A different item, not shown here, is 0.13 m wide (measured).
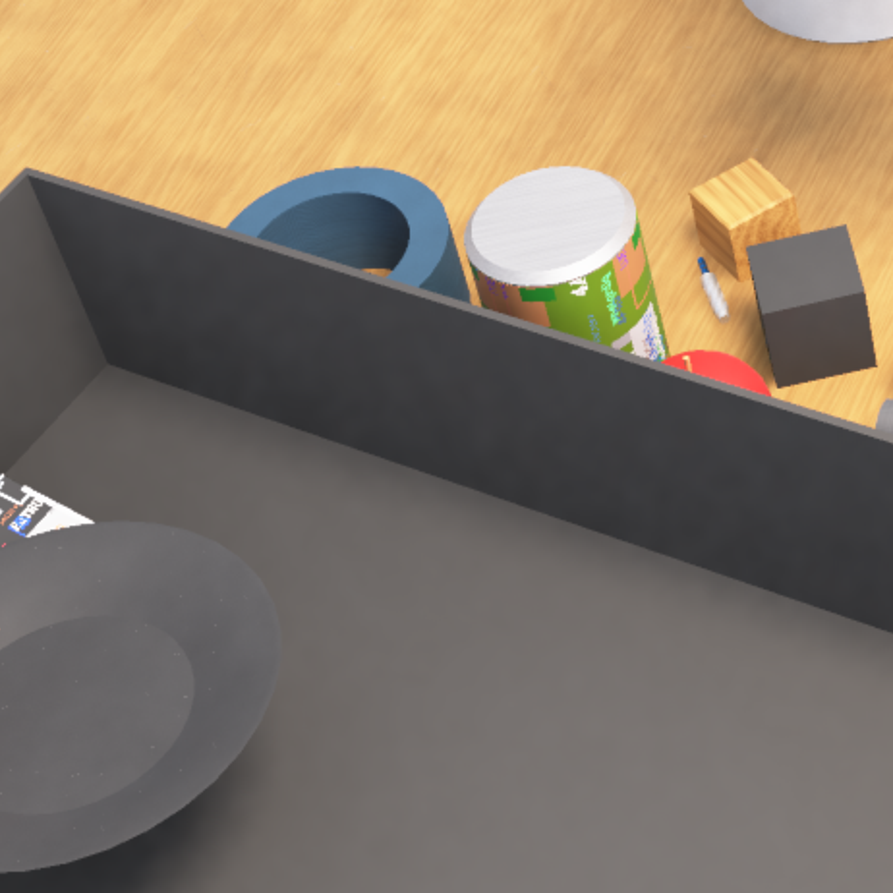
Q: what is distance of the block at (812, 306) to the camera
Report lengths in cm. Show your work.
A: Actual size ~ 4.7 cm
Opposite edges: (759, 318), (865, 294)
Size in the image = sqrt((865 - 759)**2 + (318 - 294)**2) = 109 px
Focal length ~ 2980 px
Distance = focal length * actual size / size in the image = 2980 * 4.7 / 109 = 128.5 cm
